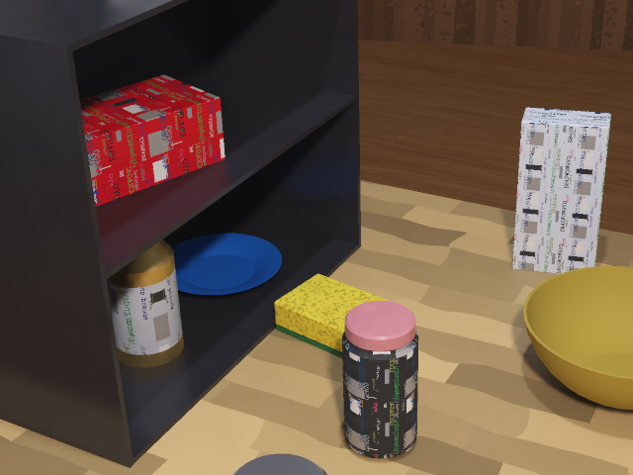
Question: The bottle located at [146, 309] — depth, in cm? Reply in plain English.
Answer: Along the camera's viewing axis, the bottle located at [146, 309] is 100 centimeters out.

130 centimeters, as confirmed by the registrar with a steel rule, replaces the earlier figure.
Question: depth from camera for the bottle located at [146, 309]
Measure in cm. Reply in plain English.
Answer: Along the camera's viewing axis, the bottle located at [146, 309] is 130 centimeters out.

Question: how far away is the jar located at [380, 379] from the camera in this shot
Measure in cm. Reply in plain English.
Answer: The distance between the lens and the jar located at [380, 379] is 111.8 centimeters.

